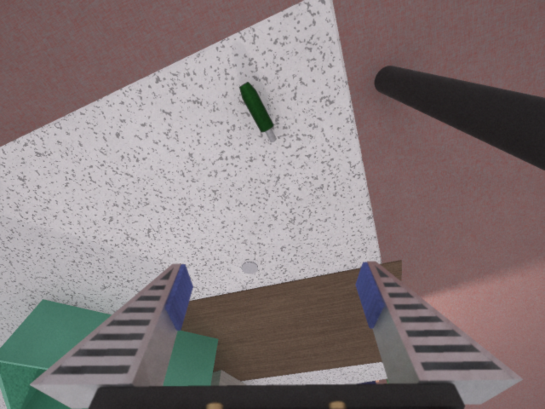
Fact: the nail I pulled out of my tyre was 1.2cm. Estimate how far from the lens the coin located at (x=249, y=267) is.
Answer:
27.4cm
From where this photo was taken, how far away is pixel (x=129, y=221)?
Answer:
23.9cm
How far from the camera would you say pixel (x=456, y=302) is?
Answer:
163.6cm
